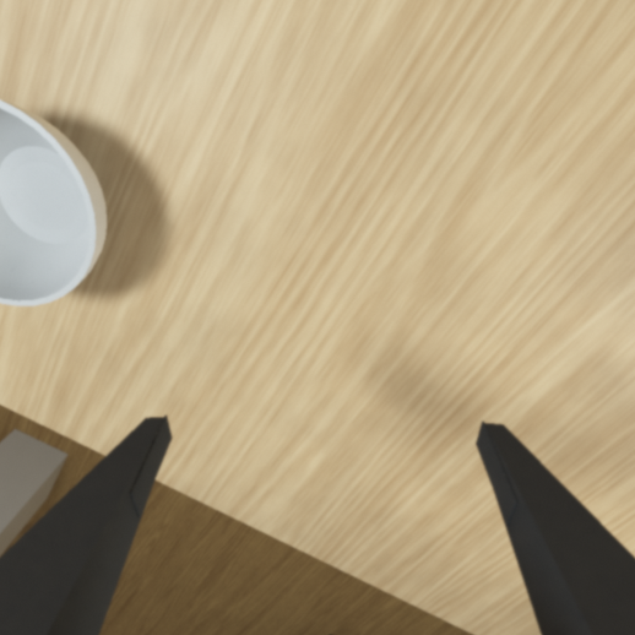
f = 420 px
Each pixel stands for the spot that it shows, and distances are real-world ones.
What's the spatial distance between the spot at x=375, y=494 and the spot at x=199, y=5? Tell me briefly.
Around 31.7 centimeters.

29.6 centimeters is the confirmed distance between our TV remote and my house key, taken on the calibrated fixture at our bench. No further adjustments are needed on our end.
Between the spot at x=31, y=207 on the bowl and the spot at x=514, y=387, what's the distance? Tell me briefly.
About 30.7 centimeters, straight-line.

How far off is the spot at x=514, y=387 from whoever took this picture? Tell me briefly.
26.9 centimeters from the camera.

